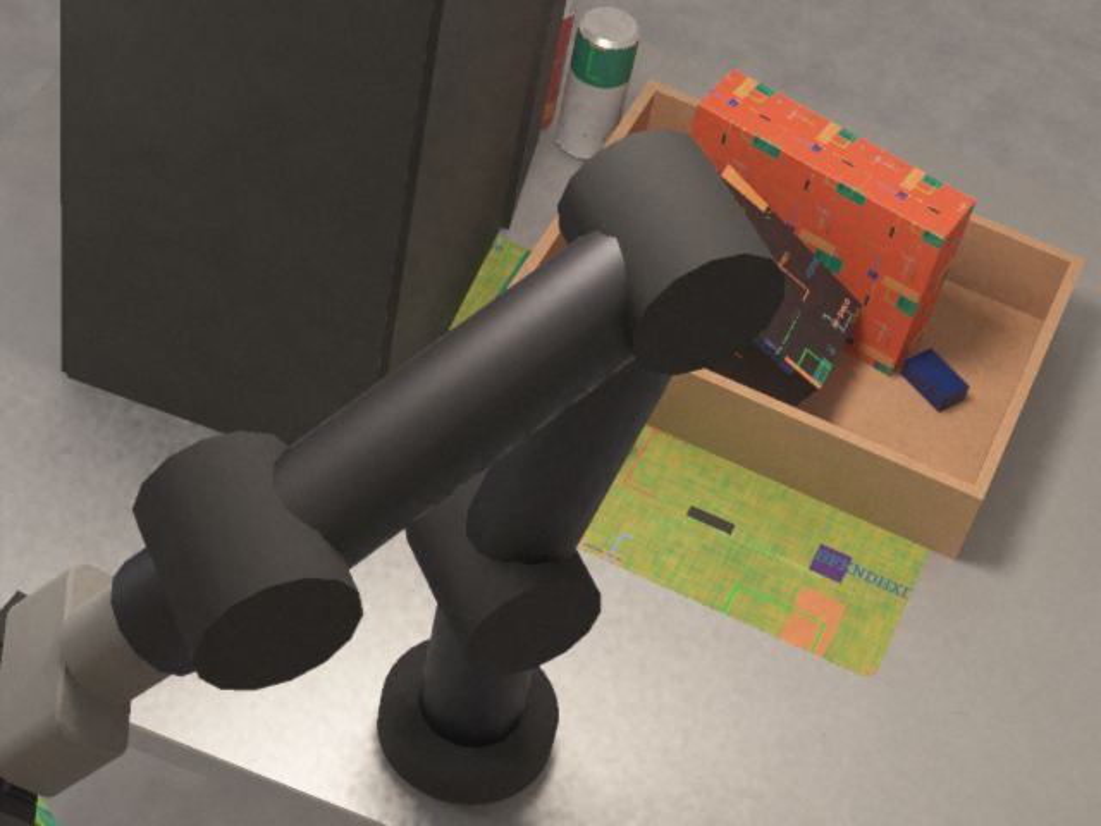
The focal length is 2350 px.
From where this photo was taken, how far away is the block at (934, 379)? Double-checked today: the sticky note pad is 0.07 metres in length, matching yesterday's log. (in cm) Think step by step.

Physical size ≈ 5.2 cm
Endpoints: (912, 358), (957, 403)
Apparent size = sqrt((957 - 912)^2 + (403 - 358)^2) = 64 px
Depth = focal length * physical size / apparent size = 2350 * 5.2 / 64 = 190.9 cm
